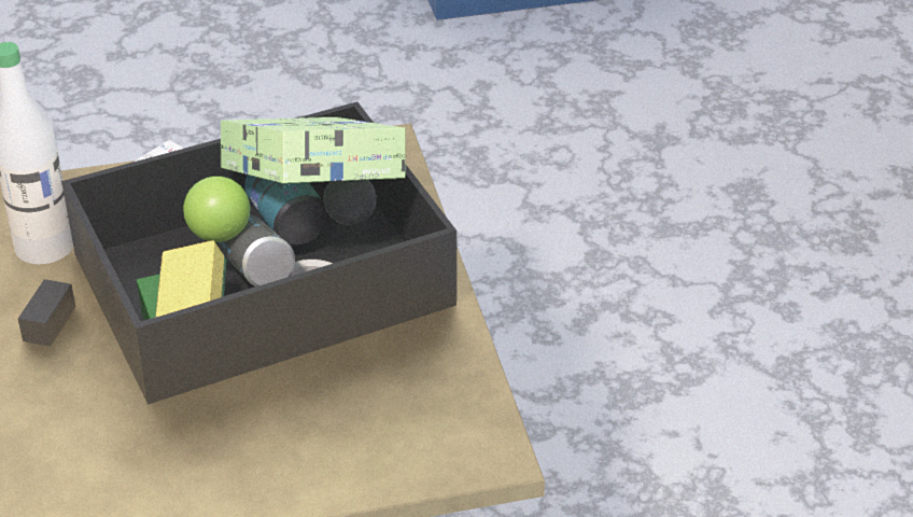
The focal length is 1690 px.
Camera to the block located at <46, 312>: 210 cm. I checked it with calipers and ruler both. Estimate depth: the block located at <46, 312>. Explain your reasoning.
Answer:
Distance ≈ 210.0 cm (given)
No estimate is needed, so the answer is 210.0 cm.
